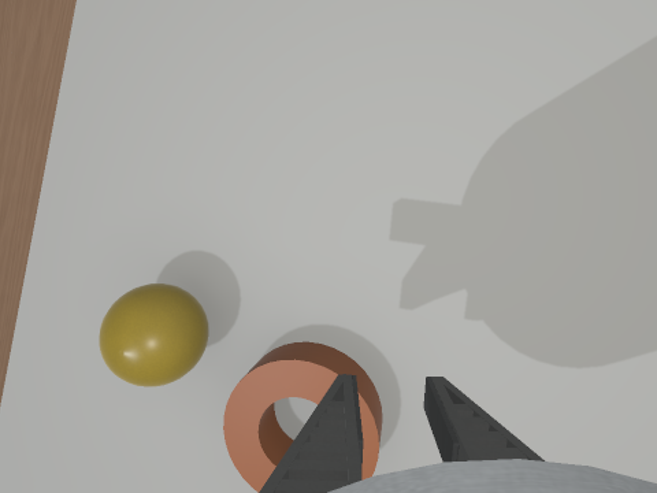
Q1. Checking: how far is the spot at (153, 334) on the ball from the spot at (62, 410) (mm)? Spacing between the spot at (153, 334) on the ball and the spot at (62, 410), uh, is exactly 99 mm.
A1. 99

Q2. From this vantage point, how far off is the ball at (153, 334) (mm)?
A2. 132

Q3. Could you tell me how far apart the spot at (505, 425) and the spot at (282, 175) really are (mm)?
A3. 124

